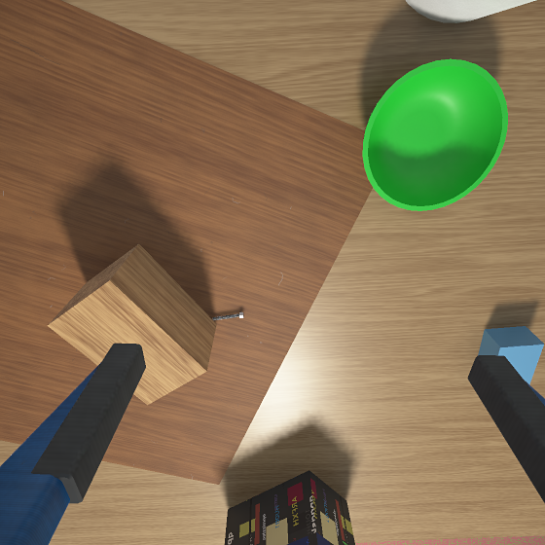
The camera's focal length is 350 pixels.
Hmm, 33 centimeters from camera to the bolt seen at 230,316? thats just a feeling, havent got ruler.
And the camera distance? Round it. 28 centimeters
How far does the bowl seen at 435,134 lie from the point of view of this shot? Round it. 22 centimeters
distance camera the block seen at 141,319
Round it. 22 centimeters
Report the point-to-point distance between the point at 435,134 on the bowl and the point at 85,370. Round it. 33 centimeters
